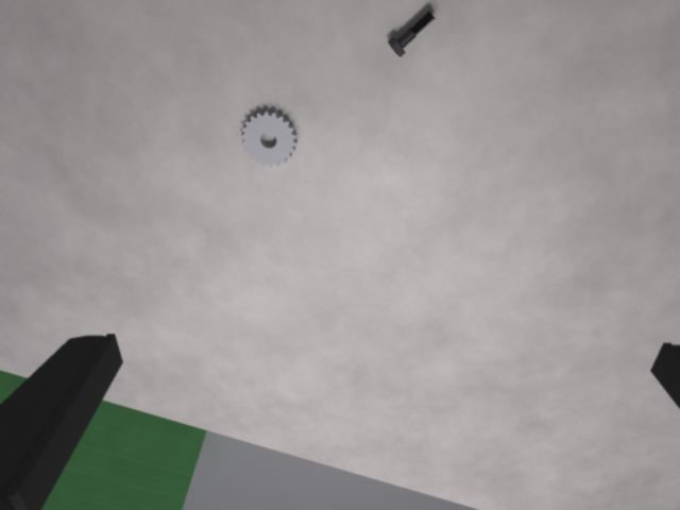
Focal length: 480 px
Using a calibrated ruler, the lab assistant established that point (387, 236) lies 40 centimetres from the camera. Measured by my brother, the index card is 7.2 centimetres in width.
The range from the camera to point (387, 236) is 40 centimetres.
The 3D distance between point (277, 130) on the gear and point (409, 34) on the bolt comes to 11.1 centimetres.
